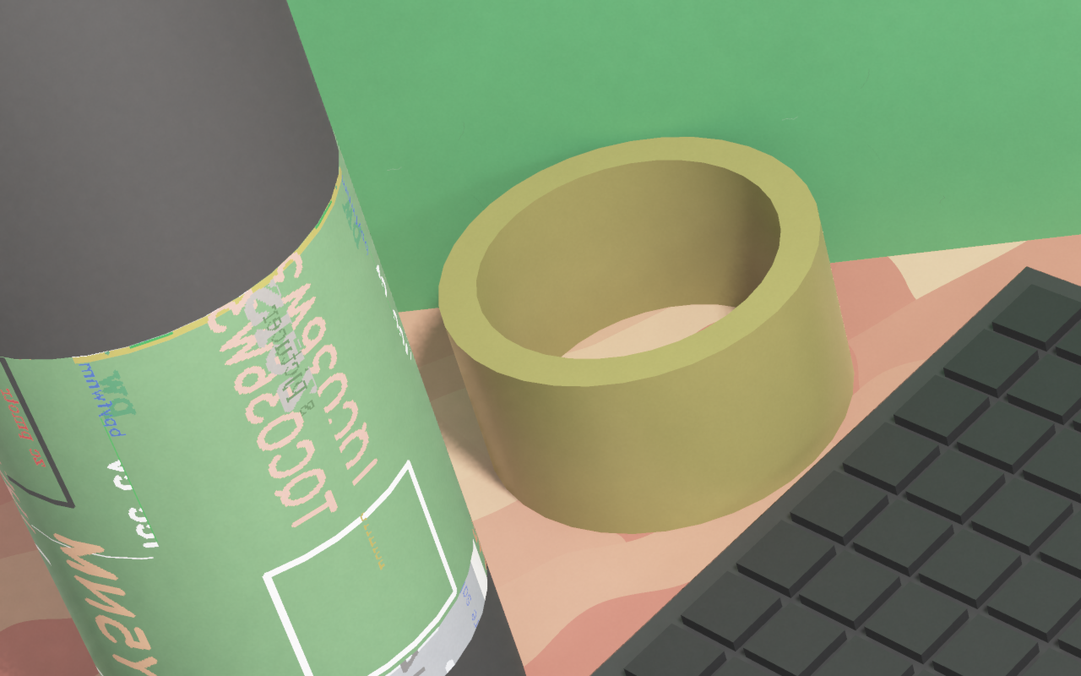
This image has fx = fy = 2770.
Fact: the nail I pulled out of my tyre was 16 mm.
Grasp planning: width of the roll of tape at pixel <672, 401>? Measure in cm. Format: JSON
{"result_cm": 9.2}
